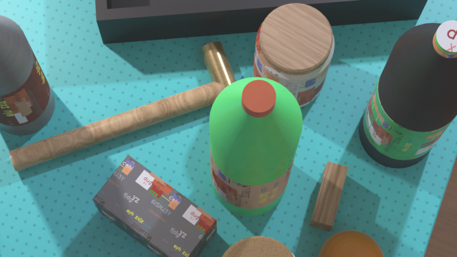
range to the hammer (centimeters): 120.9
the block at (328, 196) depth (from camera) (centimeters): 117.5
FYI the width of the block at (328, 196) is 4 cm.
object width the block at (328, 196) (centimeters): 4
